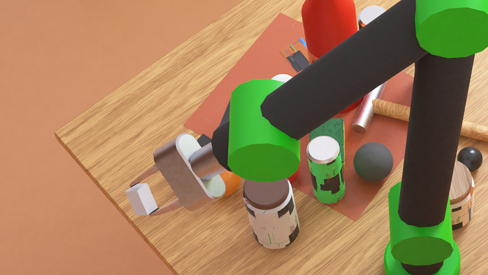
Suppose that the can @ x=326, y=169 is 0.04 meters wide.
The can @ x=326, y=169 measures 0.04 meters across.
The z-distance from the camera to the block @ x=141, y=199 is 1.38 meters.
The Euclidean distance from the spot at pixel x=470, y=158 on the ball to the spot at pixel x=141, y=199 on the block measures 0.44 meters.
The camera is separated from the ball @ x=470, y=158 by 1.55 meters.
